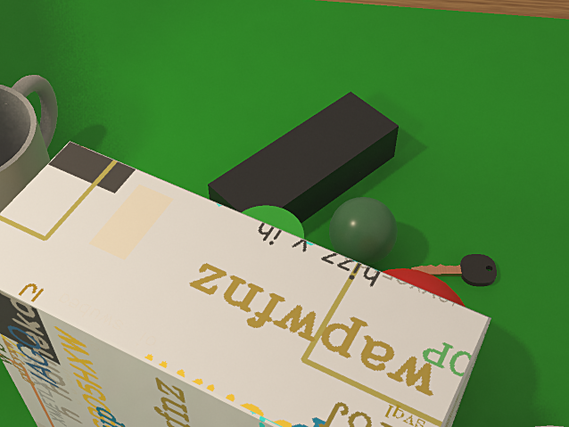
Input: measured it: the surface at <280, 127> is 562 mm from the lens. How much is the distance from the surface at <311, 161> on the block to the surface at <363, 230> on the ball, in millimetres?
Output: 65
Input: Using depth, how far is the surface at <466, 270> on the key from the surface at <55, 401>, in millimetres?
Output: 263
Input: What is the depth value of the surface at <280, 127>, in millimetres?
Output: 562
